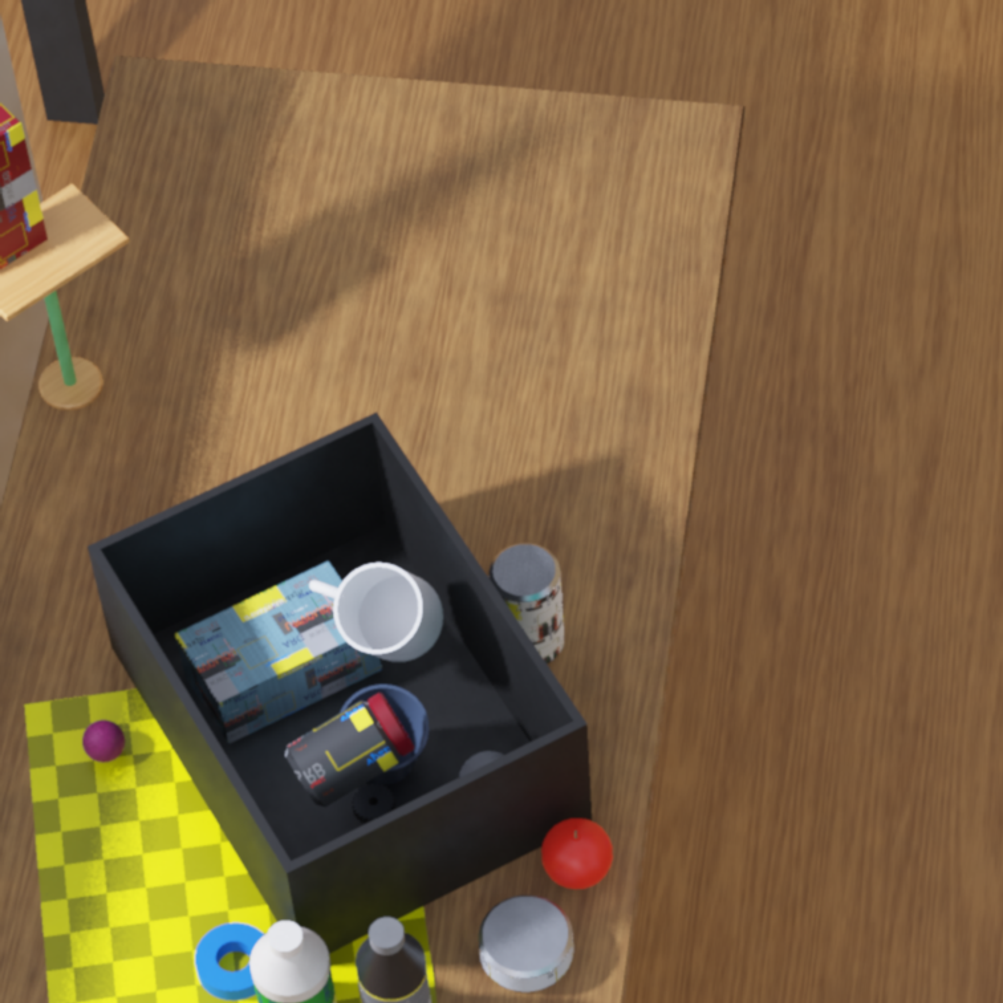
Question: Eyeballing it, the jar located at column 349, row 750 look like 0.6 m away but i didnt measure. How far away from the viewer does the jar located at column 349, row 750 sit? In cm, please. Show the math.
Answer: Physical span ≈ 6.4 cm
Edges: (330, 719), (367, 780)
Span in the image = √((367 − 330)² + (780 − 719)²) = 71 px
Focal length ≈ 3900 px
Depth = focal length × physical span ÷ span in the image = 3900 × 6.4 ÷ 71 = 351.5 cm
